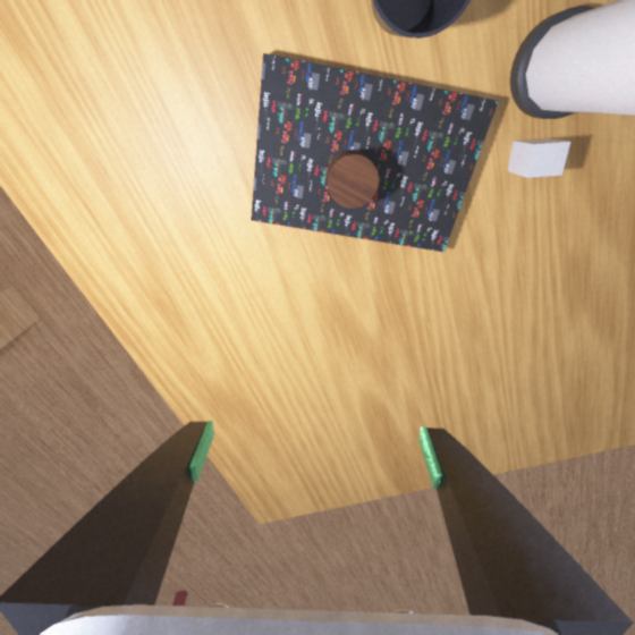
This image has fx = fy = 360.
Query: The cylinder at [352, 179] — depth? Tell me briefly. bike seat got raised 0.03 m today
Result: Close to 0.35 m.
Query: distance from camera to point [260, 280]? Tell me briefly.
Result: It's roughly 0.48 m from the lens.
